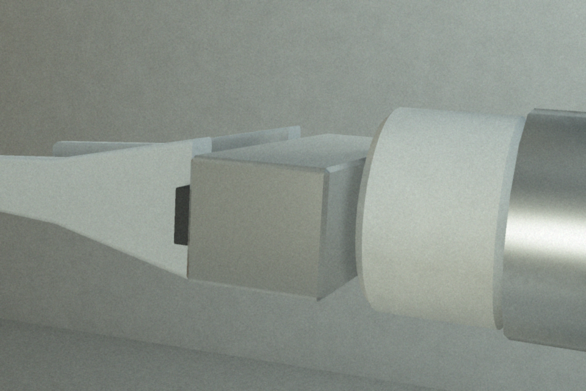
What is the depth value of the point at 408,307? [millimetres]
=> 275
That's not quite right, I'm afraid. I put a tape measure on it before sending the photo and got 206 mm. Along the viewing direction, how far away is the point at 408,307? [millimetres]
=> 206
